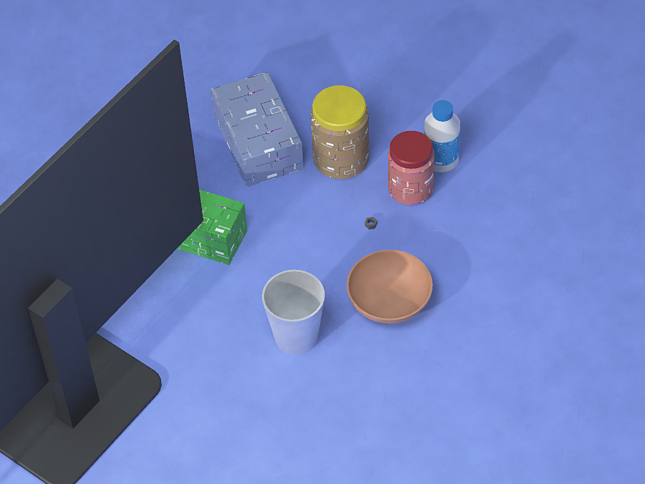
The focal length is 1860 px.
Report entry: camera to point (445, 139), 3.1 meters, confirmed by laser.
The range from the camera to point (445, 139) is 3.1 meters.
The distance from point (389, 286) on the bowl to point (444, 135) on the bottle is 0.27 meters.
